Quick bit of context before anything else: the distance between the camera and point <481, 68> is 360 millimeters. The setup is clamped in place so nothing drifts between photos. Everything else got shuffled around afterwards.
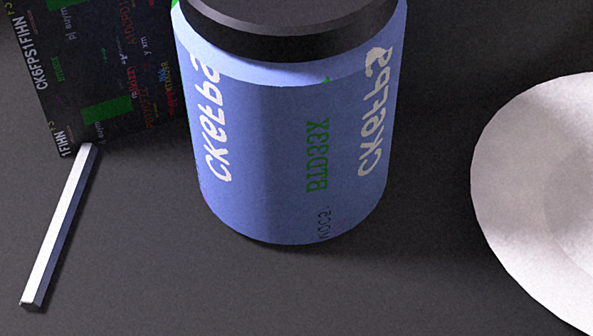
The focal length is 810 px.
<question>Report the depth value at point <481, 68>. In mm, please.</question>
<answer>360</answer>
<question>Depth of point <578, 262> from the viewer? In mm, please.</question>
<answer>316</answer>
